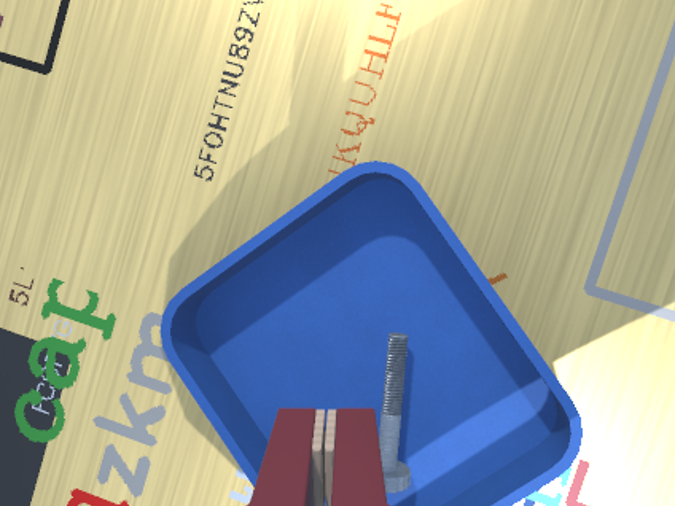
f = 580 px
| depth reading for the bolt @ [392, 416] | 16.6 cm |
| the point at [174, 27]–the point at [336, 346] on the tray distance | 11.2 cm |
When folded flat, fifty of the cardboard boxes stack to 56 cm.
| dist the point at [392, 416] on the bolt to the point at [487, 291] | 4.6 cm |
